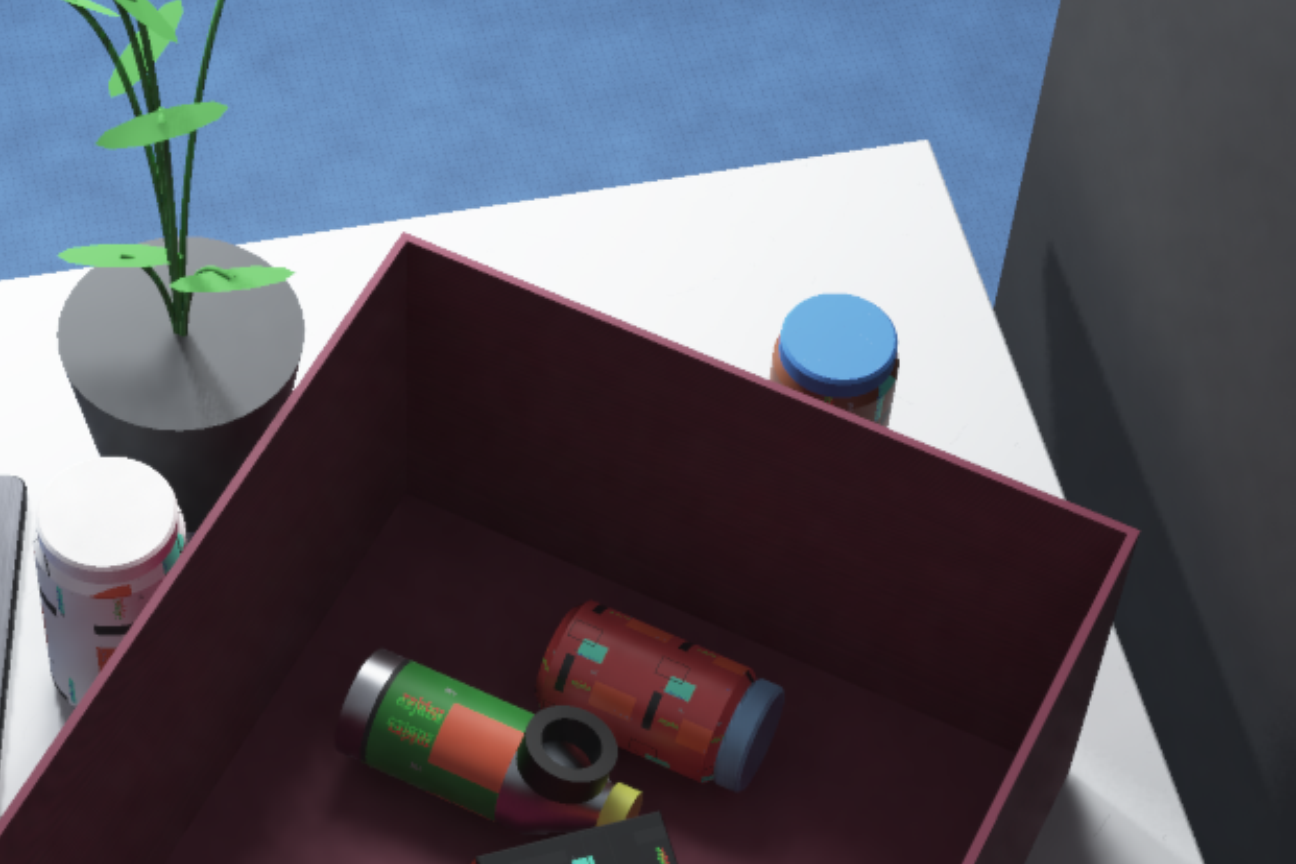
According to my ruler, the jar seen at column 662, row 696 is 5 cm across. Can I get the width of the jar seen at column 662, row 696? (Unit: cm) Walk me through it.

Real span = 5.0 cm (given)
No estimate is needed, so the answer is 5.0 cm.
